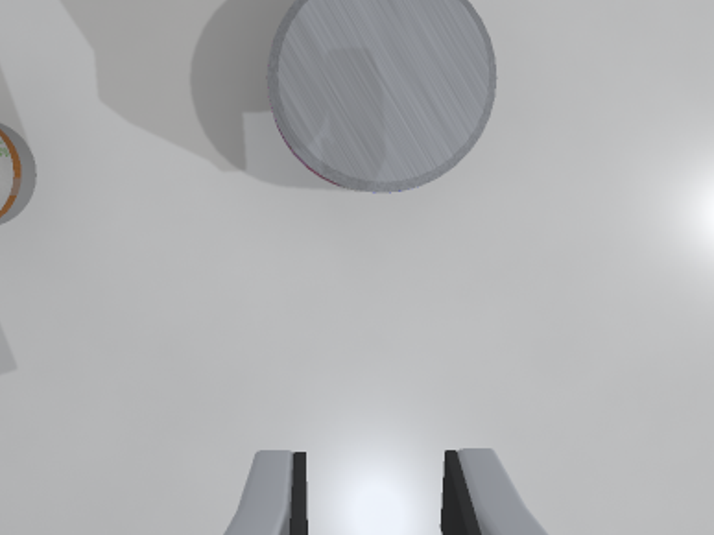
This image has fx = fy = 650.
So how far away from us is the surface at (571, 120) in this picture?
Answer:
Depth: 275 mm.
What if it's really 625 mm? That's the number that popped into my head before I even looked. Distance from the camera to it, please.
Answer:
About 275 mm.
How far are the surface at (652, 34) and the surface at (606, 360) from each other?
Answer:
About 140 mm apart.
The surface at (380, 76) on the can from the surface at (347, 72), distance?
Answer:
My estimate is 12 mm.
